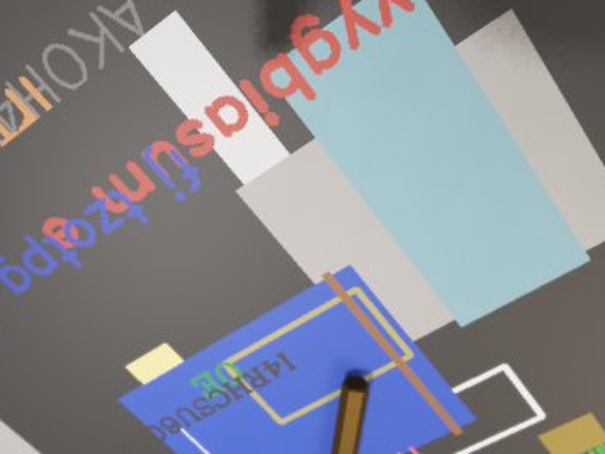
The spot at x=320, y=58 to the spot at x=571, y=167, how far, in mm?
About 76 mm.

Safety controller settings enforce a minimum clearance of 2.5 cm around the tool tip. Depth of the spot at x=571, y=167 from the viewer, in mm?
About 215 mm.

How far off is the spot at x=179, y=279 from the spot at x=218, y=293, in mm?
About 13 mm.

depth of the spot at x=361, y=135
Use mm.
About 213 mm.

